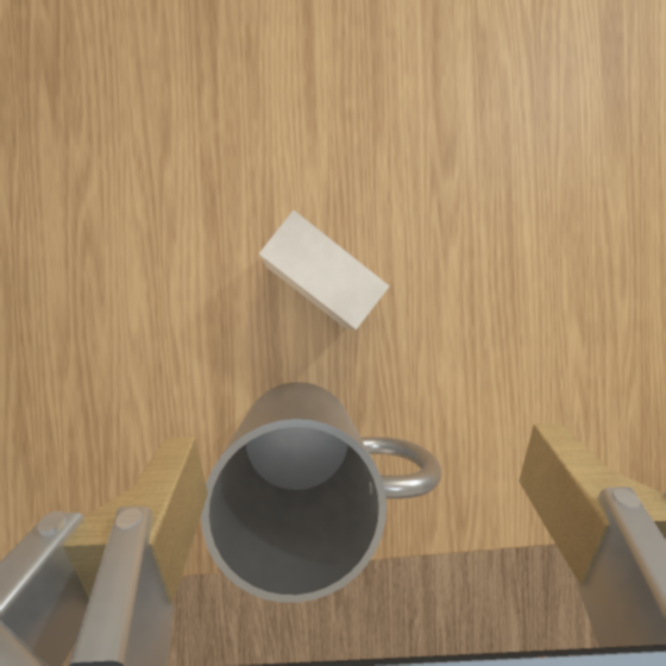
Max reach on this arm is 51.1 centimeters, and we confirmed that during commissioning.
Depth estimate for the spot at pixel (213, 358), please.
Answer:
25.2 centimeters.
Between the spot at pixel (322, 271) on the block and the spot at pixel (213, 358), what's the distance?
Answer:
9.6 centimeters.
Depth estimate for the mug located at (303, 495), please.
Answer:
24.5 centimeters.
